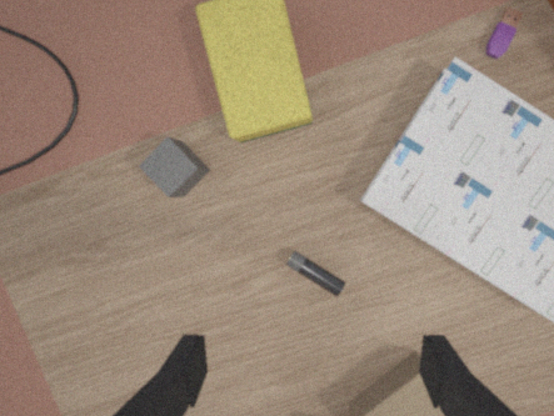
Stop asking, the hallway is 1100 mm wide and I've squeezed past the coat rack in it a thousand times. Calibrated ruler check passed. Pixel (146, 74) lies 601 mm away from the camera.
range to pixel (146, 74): 601 mm
